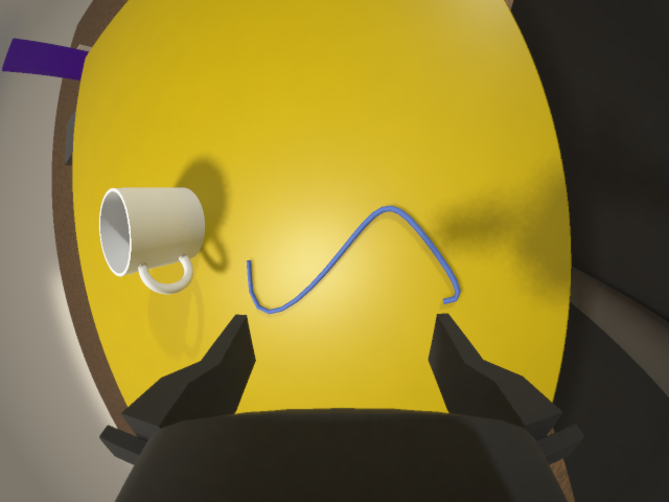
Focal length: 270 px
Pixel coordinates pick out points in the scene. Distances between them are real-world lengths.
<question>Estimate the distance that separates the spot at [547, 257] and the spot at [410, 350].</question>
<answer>Approx. 5 inches</answer>
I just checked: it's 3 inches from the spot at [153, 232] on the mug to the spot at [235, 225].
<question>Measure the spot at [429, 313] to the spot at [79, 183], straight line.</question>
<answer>Approx. 27 inches</answer>
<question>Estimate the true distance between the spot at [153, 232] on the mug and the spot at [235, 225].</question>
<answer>3 inches</answer>
